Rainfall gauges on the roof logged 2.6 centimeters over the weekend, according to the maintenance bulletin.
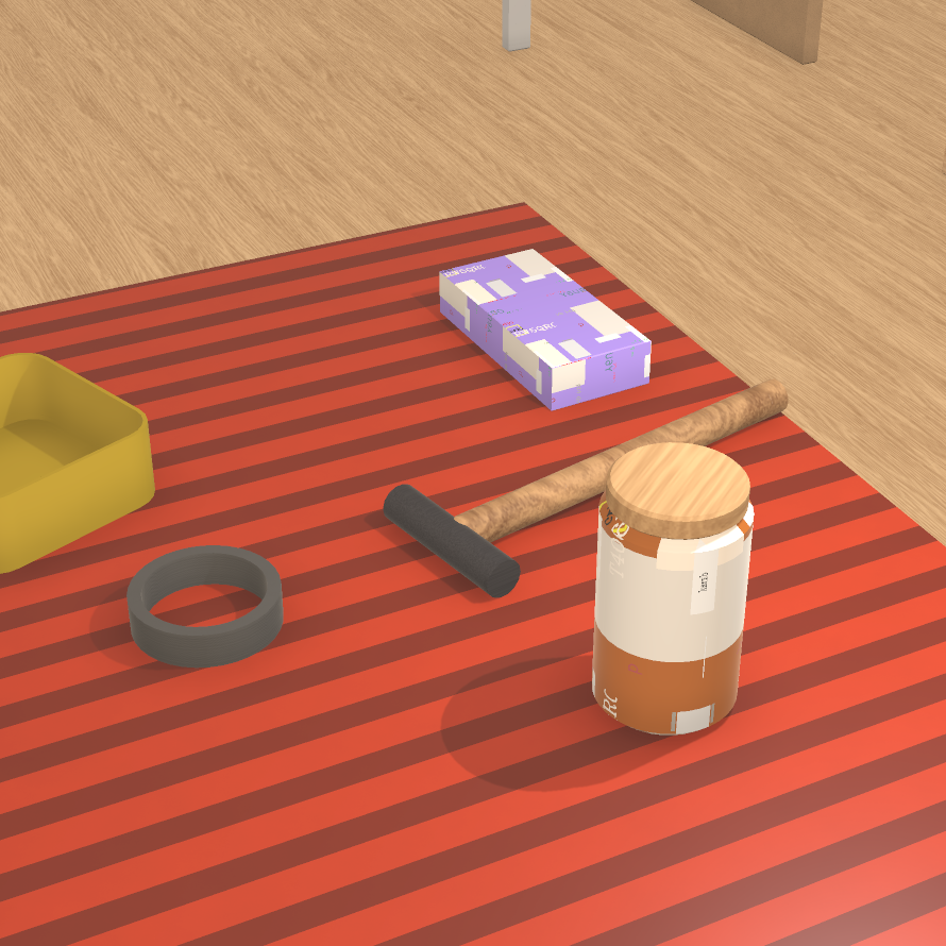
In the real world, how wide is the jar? 8.2 centimeters
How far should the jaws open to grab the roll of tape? 9 centimeters
